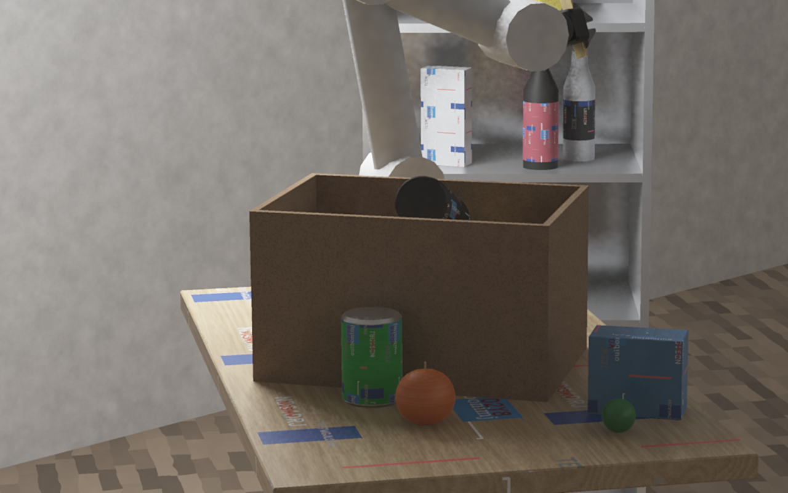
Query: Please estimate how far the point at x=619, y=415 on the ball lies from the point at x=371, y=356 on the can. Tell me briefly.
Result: ~0.31 m
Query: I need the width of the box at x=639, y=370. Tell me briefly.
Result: 0.12 m or so.
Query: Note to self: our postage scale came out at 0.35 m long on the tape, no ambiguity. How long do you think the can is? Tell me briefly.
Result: 0.12 m.
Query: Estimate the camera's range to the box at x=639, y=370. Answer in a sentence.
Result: I'd say 2.69 m.
